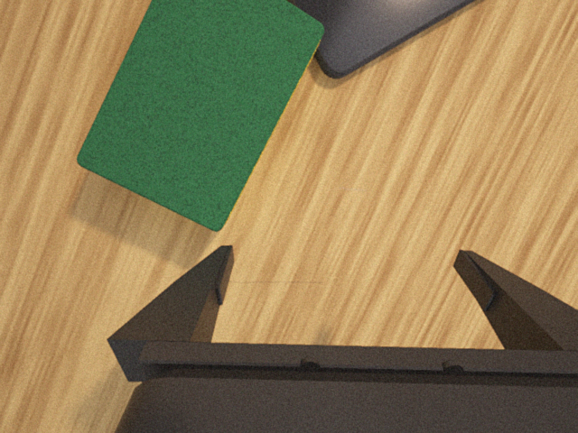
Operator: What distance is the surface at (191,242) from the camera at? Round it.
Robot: 0.17 m.
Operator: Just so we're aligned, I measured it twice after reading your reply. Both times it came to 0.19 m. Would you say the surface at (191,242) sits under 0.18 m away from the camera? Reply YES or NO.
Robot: NO.
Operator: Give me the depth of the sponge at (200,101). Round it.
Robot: 0.15 m.
